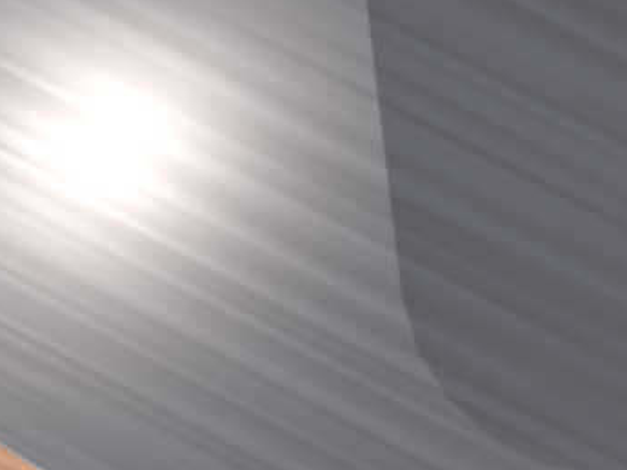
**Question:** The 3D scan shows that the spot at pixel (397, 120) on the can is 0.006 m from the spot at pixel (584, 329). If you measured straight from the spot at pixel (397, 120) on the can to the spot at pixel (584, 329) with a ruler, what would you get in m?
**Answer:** 0.006 m.

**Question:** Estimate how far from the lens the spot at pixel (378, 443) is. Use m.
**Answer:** Around 0.016 m.

